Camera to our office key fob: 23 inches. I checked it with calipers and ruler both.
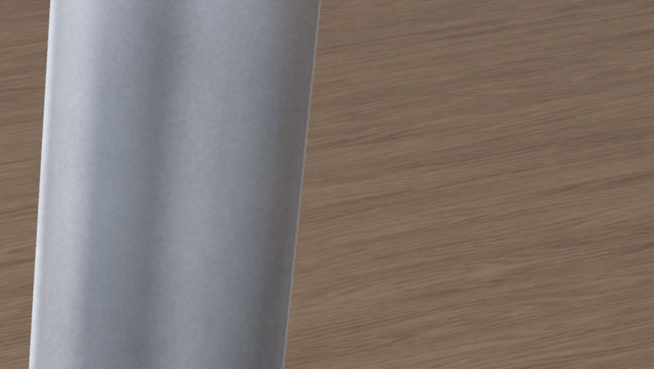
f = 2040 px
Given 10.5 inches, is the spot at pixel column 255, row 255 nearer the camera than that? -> no
